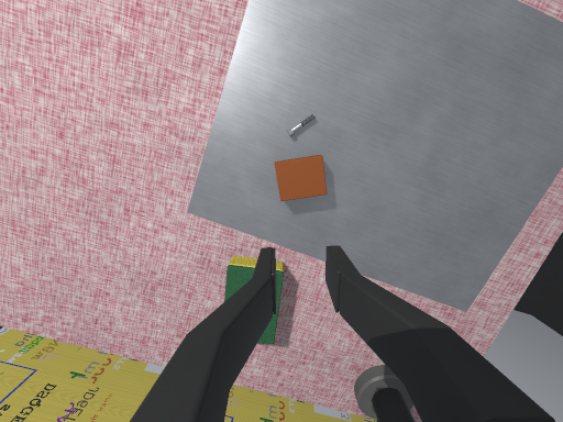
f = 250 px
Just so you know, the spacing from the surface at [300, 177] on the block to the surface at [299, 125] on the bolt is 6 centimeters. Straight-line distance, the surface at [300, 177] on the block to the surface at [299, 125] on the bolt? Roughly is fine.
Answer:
From what you told me, 6 centimeters.
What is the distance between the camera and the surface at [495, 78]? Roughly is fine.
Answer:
Depth: 28 centimeters.
